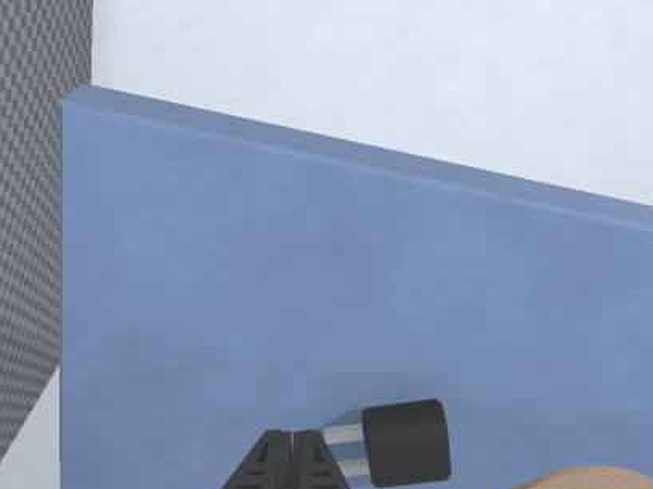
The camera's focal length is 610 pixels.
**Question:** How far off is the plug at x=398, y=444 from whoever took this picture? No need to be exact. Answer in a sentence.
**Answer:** In camera coordinates, the plug at x=398, y=444 has a depth of 25 cm.

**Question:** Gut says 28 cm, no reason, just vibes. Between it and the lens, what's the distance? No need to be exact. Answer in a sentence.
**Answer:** The camera depth at the plug at x=398, y=444 is 25 cm.

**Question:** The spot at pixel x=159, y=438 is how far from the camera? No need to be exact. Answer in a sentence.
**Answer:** The depth of the spot at pixel x=159, y=438 is 28 cm.

